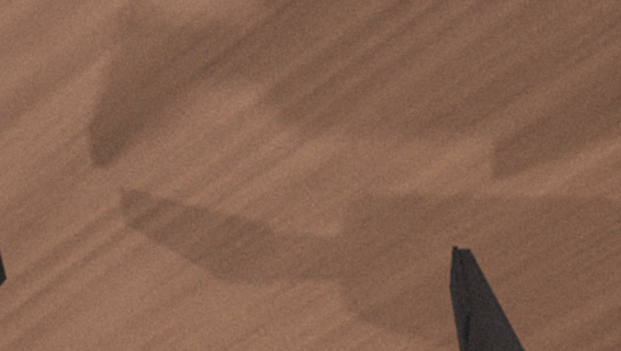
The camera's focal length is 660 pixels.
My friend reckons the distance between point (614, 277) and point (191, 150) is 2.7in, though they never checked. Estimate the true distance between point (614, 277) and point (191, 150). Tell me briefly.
About 4.7in, straight-line.
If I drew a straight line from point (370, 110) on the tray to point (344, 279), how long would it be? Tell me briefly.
That's roughly 2in.
